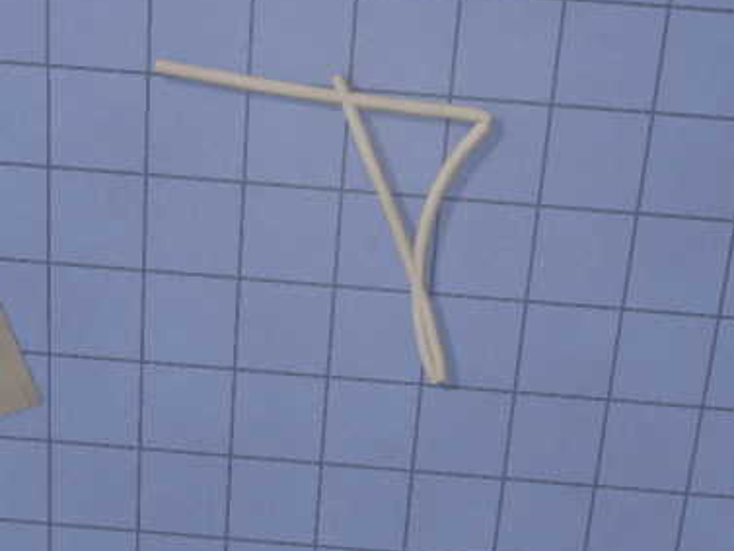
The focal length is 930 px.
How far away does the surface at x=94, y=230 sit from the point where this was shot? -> 0.418 m
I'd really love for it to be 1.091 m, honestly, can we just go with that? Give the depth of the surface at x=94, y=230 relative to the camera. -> 0.418 m
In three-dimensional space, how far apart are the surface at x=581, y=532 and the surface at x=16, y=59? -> 0.336 m
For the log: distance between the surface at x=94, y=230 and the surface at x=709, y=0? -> 0.281 m
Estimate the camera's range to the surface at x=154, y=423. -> 0.437 m
